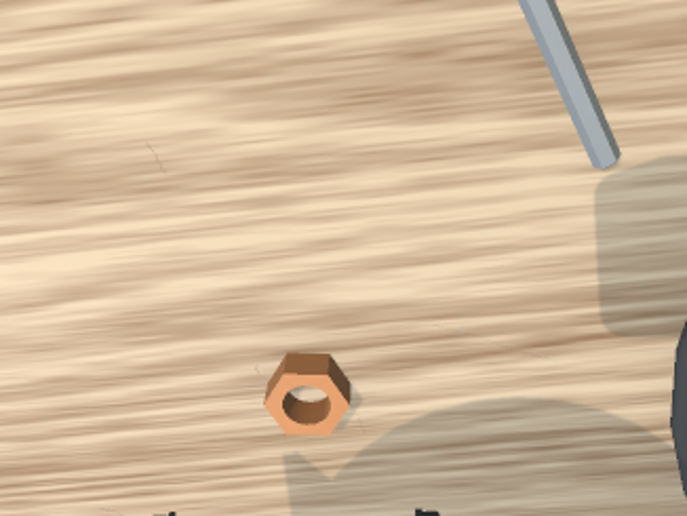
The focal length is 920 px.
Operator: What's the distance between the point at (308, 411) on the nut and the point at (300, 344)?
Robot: Approximately 13 millimetres.
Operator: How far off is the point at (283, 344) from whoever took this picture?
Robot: About 158 millimetres.
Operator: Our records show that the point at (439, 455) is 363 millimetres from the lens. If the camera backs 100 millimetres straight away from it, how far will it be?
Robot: It works out to 463 millimetres.
